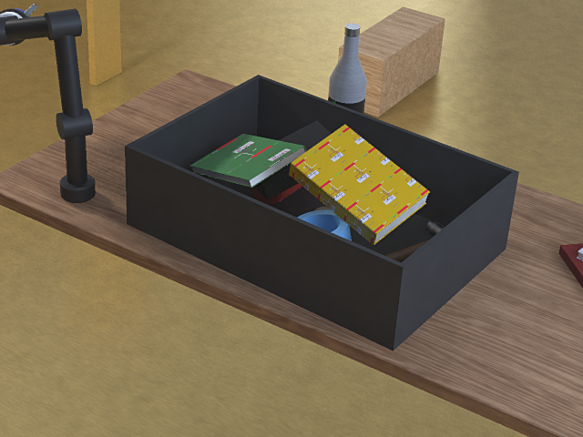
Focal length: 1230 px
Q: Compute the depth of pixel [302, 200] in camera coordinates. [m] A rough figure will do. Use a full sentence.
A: Pixel [302, 200] is at a depth of 2.4 m.
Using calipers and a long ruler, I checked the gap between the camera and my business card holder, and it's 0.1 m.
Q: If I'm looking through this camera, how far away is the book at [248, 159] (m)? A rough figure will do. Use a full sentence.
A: The camera sees the book at [248, 159] at a depth of 2.3 m.
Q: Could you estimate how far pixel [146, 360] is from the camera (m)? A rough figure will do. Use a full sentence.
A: Pixel [146, 360] sits 3.3 m from the camera.
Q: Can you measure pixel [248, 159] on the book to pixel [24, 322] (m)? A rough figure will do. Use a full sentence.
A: Pixel [248, 159] on the book and pixel [24, 322] are 1.4 m apart.
